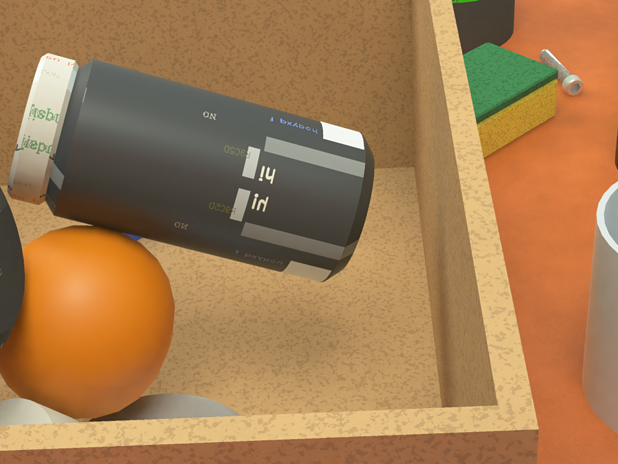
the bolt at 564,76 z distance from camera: 31.4 inches
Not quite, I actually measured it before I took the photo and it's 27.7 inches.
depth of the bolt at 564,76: 27.7 inches
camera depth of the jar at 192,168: 16.9 inches
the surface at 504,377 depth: 11.5 inches
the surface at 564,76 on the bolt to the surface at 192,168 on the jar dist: 13.3 inches
